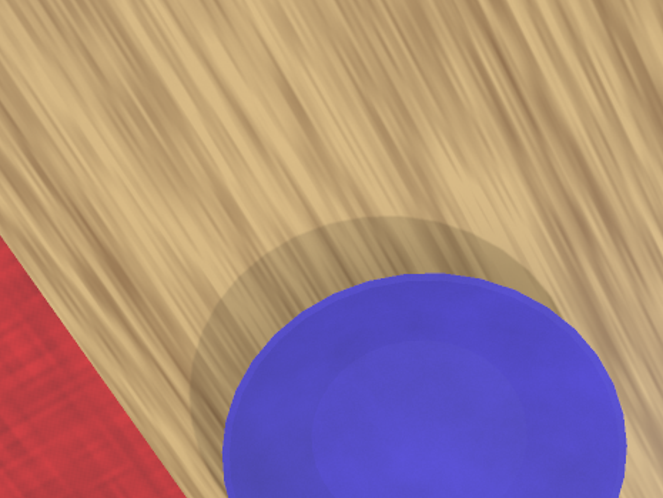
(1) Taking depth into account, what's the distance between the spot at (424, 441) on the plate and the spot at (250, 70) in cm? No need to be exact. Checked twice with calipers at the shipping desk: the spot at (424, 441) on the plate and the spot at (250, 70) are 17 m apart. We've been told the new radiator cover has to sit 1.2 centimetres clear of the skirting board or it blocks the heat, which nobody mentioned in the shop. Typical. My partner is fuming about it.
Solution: That 17 m doesn't fit this picture. I'd estimate 17 centimetres.
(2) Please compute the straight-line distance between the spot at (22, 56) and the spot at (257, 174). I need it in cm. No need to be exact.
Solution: 10 centimetres.
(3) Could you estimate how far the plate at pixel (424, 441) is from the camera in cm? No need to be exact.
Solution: 35 centimetres.
